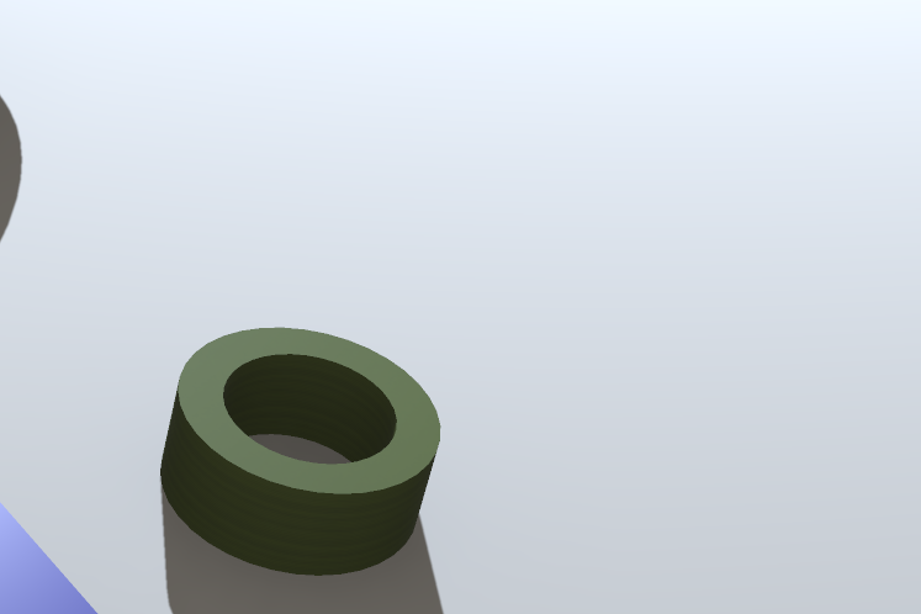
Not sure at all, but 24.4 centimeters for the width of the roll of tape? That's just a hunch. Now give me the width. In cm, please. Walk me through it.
Depth ≈ 51.6 cm
Edges: (171, 415), (426, 488)
Apparent span = √((426 - 171)² + (488 - 415)²) = 265 px
Focal length ≈ 2890 px
Actual span = depth · apparent span / focal length = 51.6 · 265 / 2890 = 4.7 cm
